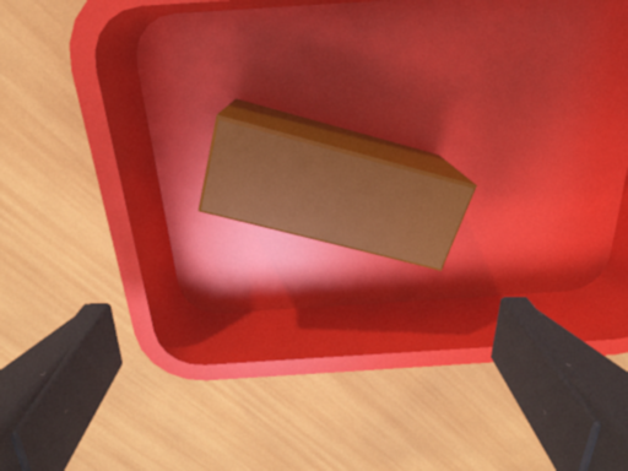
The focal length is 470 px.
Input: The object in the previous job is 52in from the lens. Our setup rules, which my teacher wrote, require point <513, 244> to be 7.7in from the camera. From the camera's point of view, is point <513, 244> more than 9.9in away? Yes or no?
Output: No.
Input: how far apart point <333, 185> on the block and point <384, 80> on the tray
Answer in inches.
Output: 1.9in.
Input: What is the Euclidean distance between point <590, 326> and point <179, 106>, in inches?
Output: 5.9in.
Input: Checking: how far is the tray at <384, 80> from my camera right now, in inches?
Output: 5.7in.
